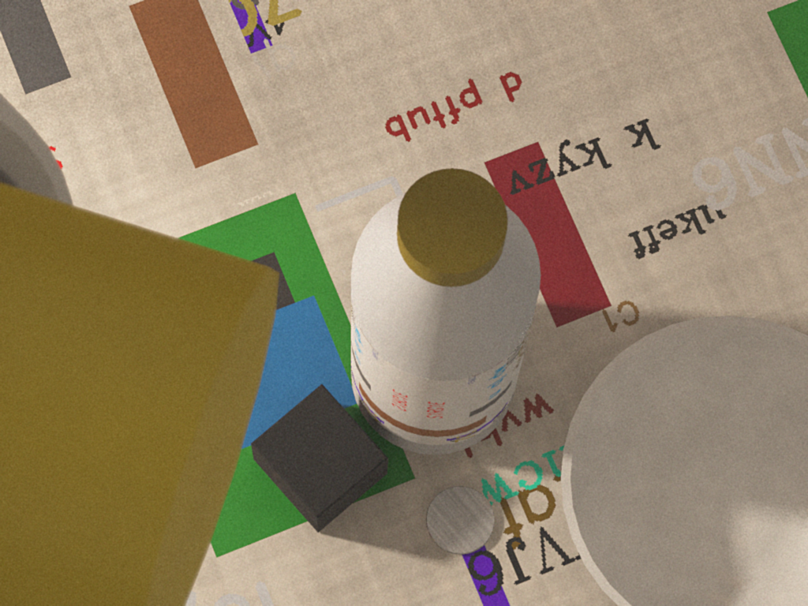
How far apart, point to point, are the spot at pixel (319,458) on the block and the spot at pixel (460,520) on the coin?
Approximately 5.4 cm.
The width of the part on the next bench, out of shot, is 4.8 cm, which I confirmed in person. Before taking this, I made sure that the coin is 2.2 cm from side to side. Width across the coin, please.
2.2 cm.
